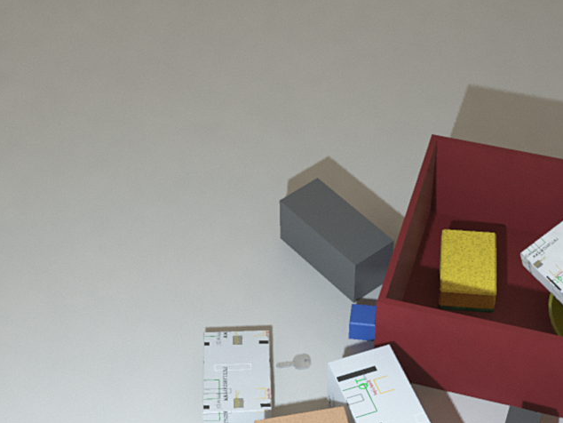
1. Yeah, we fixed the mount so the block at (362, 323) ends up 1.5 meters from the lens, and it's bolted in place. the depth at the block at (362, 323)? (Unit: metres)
1.5
